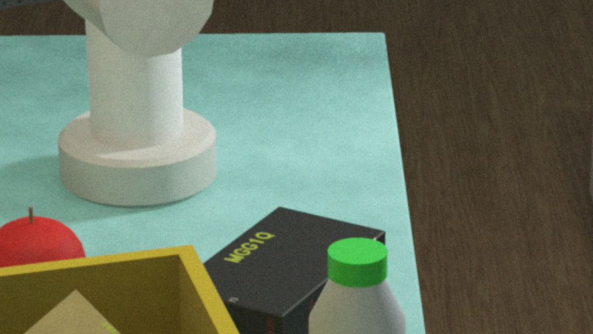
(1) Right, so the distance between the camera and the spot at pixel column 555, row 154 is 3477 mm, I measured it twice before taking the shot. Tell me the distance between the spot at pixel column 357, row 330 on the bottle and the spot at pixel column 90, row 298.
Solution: About 135 mm
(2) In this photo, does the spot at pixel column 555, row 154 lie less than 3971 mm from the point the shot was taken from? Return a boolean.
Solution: True
